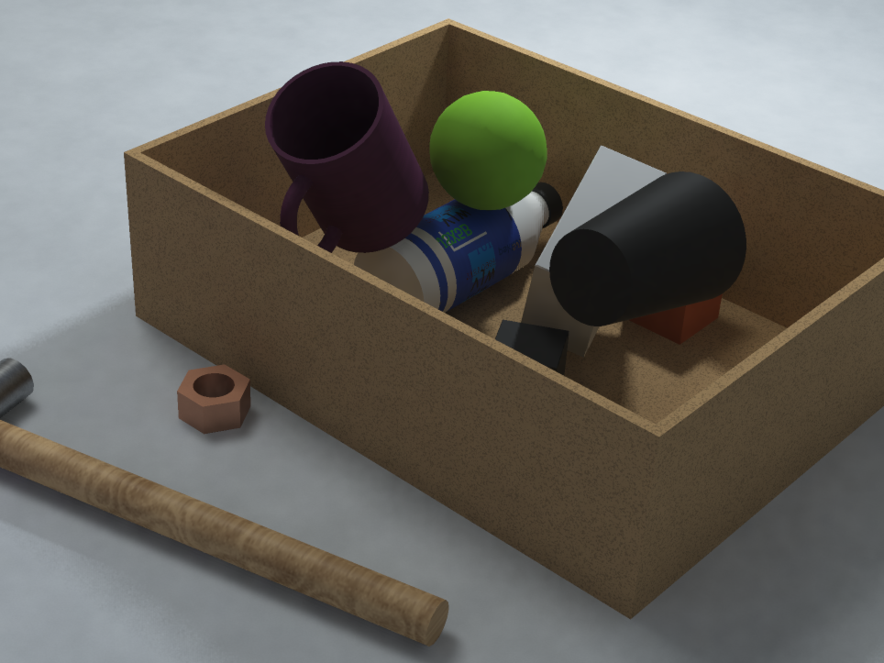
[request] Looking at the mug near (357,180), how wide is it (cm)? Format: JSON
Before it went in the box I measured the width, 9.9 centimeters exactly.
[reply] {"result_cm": 9.9}
